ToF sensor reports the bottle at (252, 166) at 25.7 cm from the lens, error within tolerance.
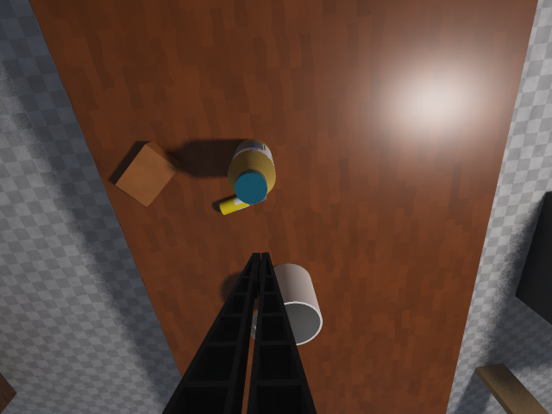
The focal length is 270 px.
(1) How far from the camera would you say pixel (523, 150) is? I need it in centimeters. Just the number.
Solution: 103.6
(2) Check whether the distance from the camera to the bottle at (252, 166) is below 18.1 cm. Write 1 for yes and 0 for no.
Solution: 0
